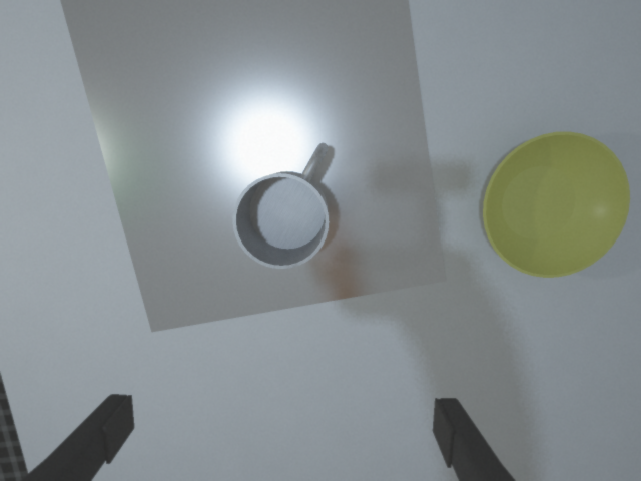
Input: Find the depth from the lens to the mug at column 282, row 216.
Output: Roughly 44.2 centimeters
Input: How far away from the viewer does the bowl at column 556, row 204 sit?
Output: Roughly 43.9 centimeters
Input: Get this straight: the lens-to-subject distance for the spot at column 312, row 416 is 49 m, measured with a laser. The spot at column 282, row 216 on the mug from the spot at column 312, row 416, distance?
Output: Roughly 23.6 centimeters
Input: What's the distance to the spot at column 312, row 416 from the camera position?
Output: I think there's been a mix-up: it looks like 49 centimeters, not 49 m.
